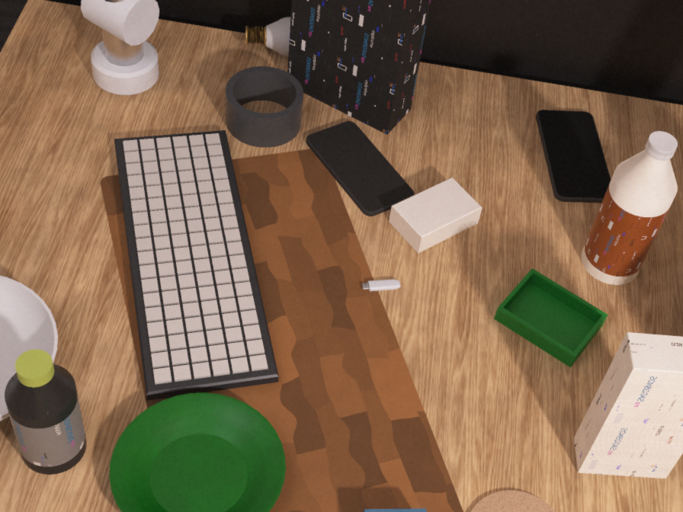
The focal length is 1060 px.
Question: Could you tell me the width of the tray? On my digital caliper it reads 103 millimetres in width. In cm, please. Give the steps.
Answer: True size = 10.3 cm, as given
There's nothing to calculate: the width is 10.3 cm.
